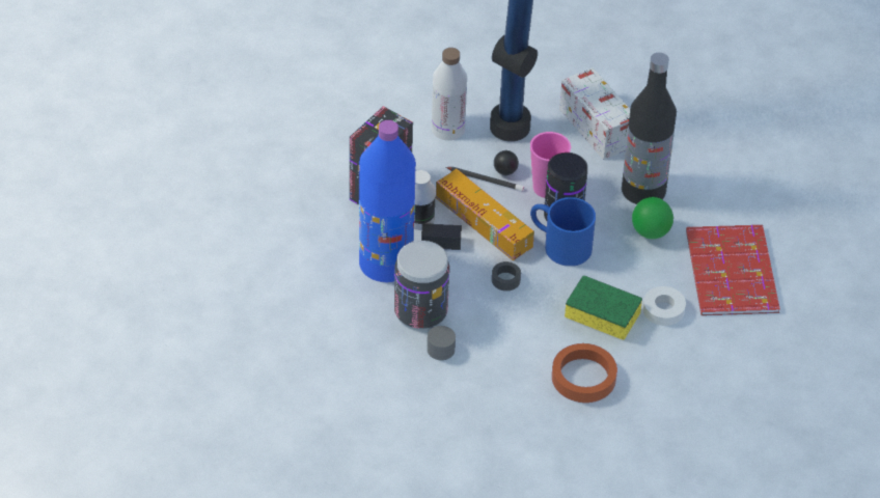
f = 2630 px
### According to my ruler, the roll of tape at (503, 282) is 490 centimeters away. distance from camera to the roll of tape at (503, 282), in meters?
4.9

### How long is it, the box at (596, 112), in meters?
0.18

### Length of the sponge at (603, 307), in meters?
0.13

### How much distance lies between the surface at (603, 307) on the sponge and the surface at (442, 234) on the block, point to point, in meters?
0.35

